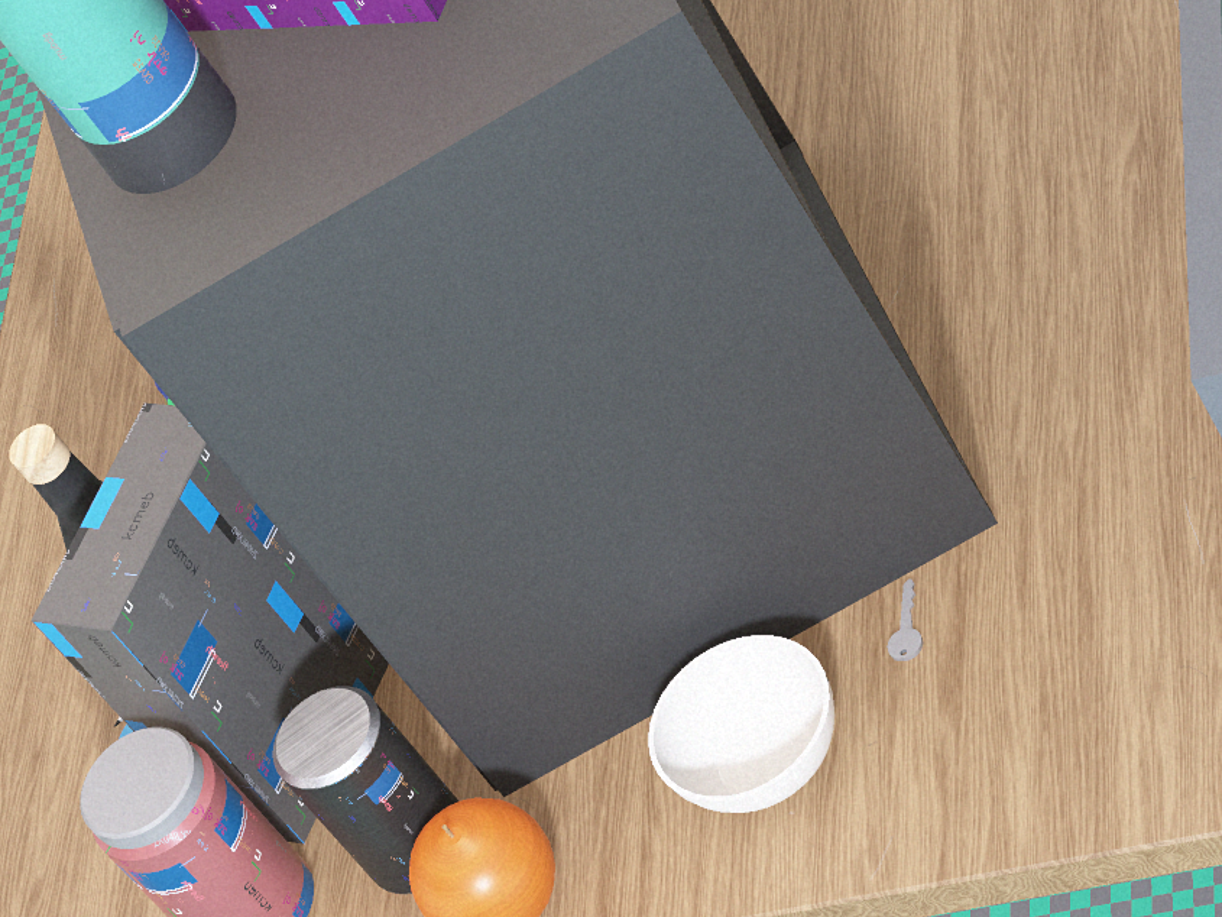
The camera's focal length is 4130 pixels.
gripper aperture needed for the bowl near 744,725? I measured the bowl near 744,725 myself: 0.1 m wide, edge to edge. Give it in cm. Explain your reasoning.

True size ≈ 10.0 cm (from the question)
There's nothing to calculate: the width is 10.0 cm.
